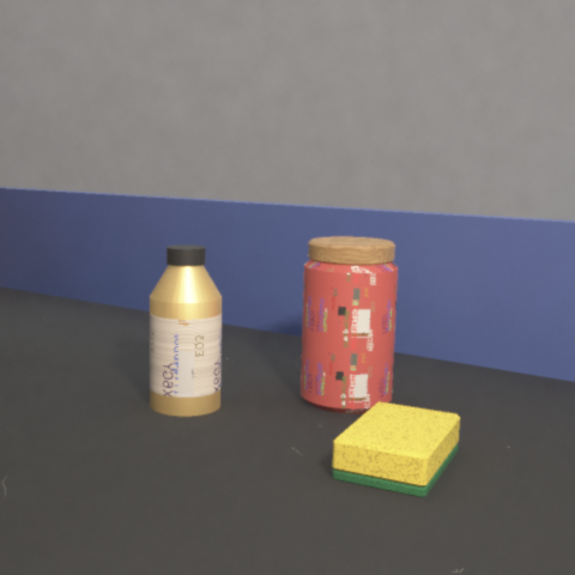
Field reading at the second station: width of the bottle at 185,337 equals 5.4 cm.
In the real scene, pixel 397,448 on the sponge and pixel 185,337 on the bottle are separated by 19.2 cm, point to point.
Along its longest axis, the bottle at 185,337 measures 12.9 cm.
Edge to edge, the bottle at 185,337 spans 5.4 cm.
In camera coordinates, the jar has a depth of 63.2 cm.
